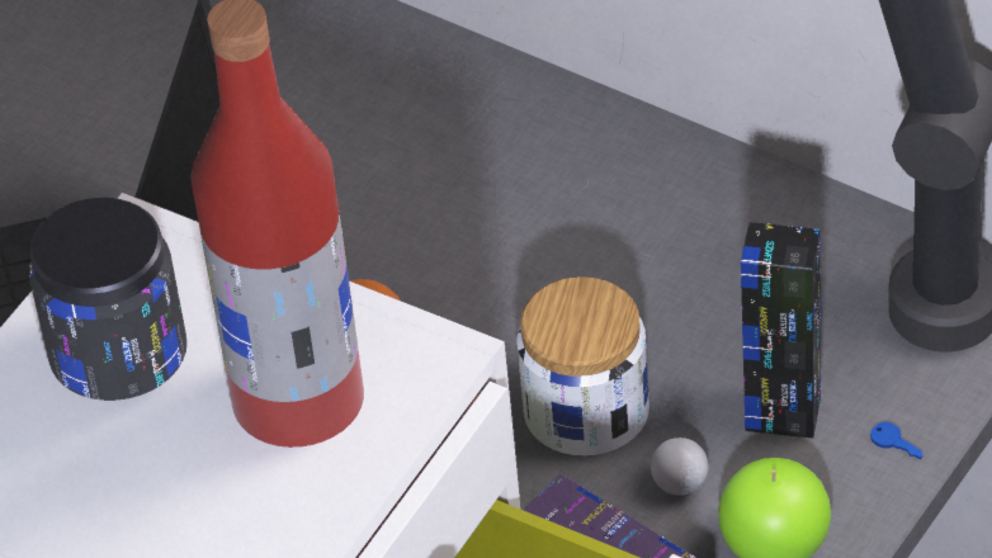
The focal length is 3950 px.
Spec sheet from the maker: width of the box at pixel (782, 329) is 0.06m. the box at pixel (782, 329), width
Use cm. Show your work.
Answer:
Physical size ≈ 6.0 cm (your figure)
There's nothing to calculate: the width is 6.0 cm.
